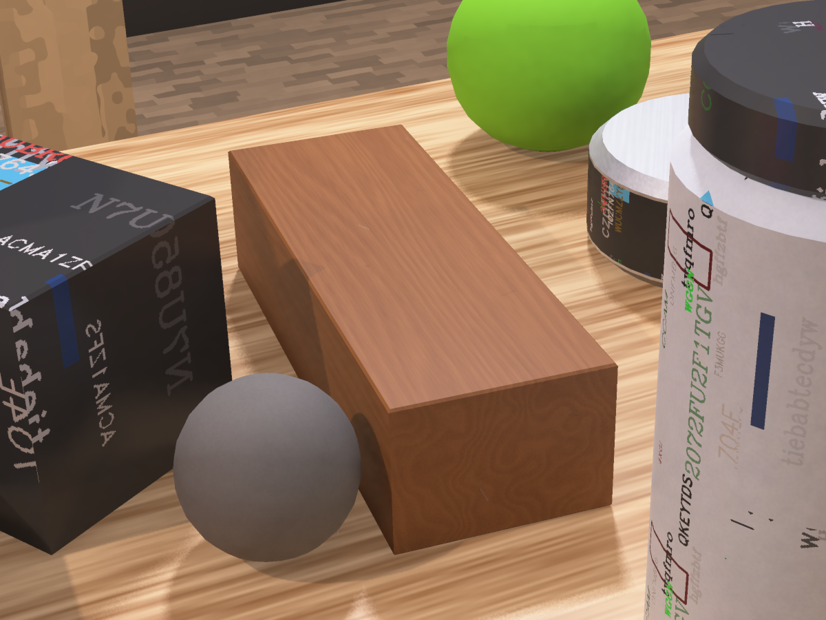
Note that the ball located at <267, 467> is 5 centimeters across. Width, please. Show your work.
True size ≈ 5.0 cm (from the question)
Answer: 5.0 cm
